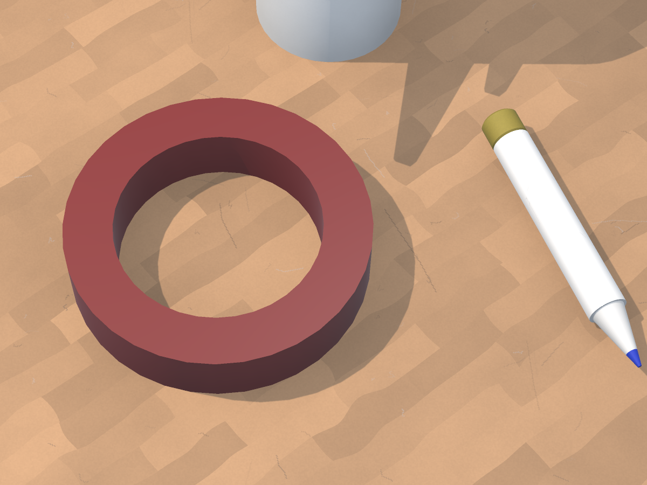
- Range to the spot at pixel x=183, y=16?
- 63.6 centimetres
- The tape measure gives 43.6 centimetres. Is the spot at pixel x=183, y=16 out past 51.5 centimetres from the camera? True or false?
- false
